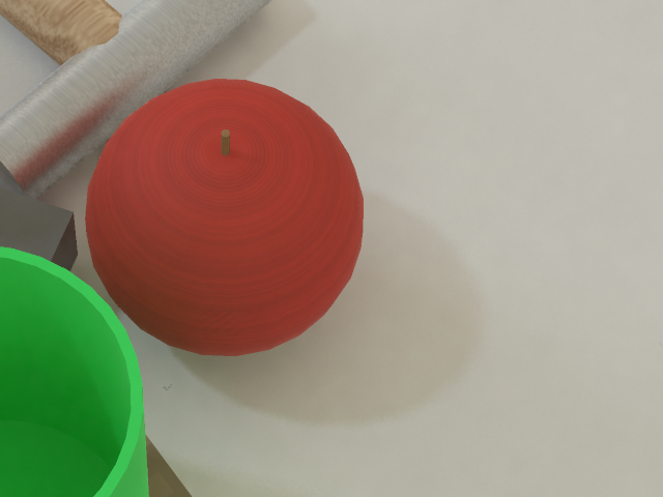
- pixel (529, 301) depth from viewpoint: 75 centimeters.
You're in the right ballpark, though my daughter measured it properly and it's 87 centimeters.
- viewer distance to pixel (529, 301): 87 centimeters.
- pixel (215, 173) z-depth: 79 centimeters.
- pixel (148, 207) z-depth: 79 centimeters.
